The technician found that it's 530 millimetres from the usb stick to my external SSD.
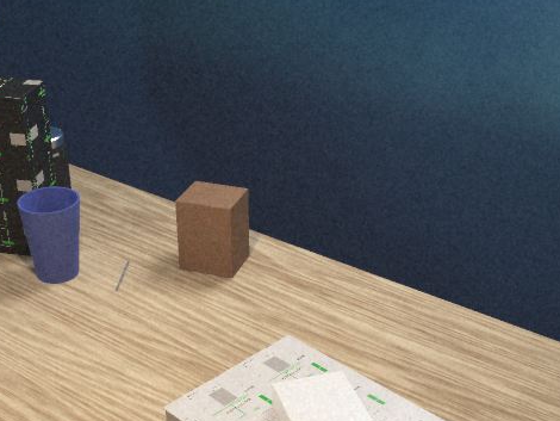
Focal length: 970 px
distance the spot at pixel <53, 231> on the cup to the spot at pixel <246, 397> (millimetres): 338
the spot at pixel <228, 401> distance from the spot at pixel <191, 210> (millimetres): 295
